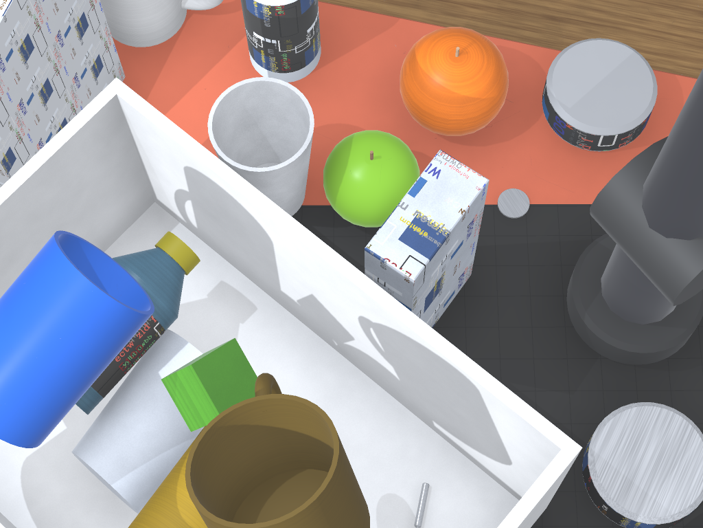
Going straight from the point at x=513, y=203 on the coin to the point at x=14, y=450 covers 41.2 centimeters.
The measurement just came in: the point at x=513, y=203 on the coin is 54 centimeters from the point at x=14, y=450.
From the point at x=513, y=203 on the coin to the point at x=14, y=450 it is 54 centimeters.
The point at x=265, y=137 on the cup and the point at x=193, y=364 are 31.1 centimeters apart.
